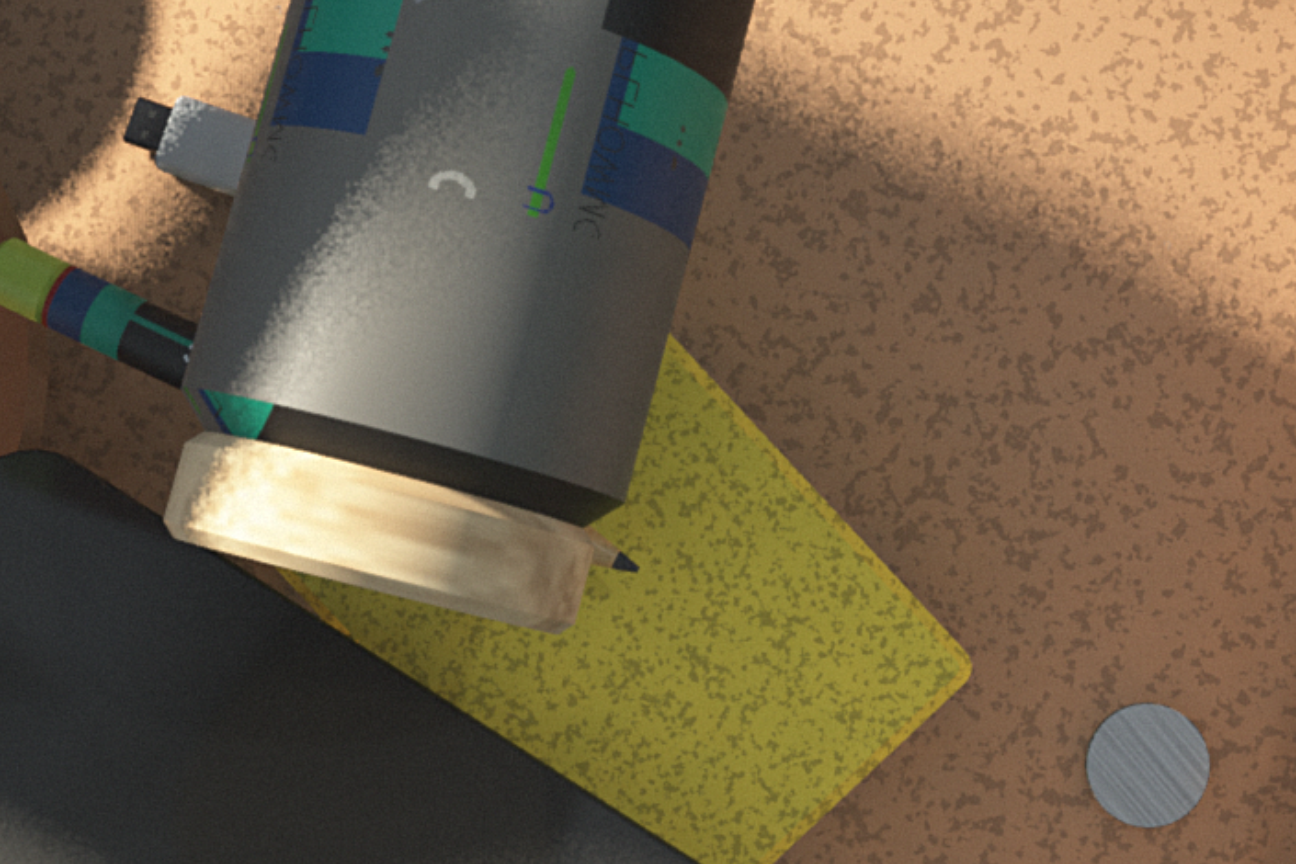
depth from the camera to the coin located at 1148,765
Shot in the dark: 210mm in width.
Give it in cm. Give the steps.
Real size ≈ 2.1 cm
Edges: (1085, 765), (1208, 765)
Apparent size = 1208 − 1085 = 123 px
Focal length ≈ 2610 px
Depth = focal length × real size / apparent size = 2610 × 2.1 / 123 = 44.6 cm
